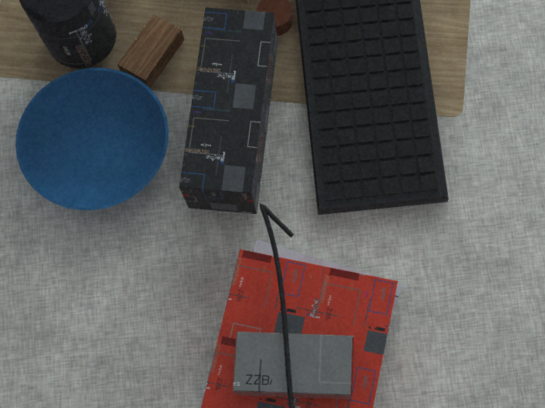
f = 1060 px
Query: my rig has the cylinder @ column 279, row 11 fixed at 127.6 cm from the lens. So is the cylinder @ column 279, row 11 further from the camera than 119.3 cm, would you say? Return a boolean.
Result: true
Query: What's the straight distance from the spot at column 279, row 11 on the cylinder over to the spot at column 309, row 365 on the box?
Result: 44.1 cm
